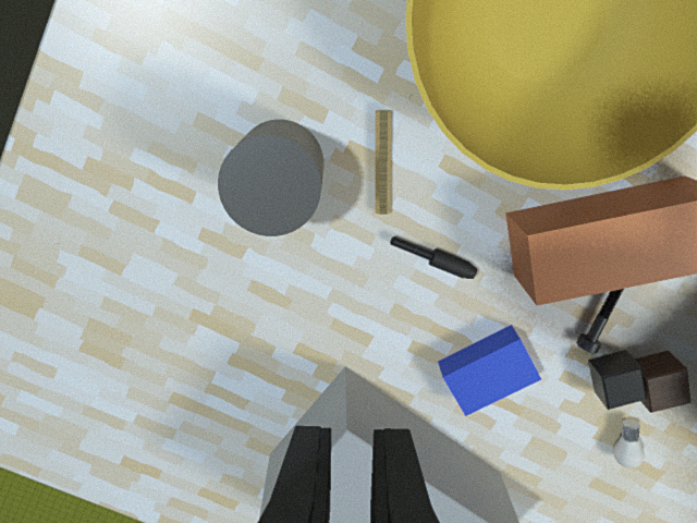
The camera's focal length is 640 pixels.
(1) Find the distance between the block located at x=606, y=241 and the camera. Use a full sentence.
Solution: In camera coordinates, the block located at x=606, y=241 has a depth of 37 cm.
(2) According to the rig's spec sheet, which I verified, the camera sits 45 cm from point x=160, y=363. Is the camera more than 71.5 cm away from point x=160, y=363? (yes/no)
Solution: no
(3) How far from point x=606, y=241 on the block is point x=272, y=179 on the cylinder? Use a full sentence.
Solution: Point x=272, y=179 on the cylinder and point x=606, y=241 on the block are 19.6 cm apart.
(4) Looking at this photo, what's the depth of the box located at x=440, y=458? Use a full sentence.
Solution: The distance from the camera to the box located at x=440, y=458 is 43.3 cm.
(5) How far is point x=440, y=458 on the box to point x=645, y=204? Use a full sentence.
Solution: From point x=440, y=458 on the box to point x=645, y=204 it is 21 cm.
